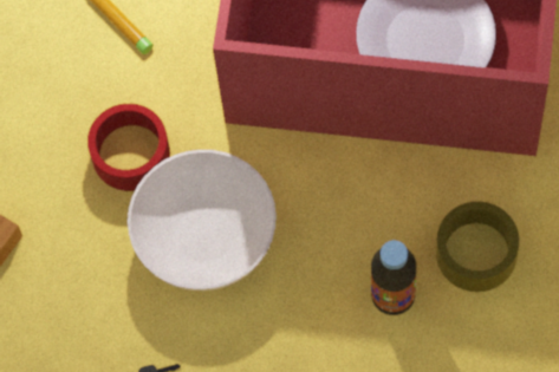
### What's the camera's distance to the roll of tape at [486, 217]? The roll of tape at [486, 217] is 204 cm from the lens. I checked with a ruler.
204 cm

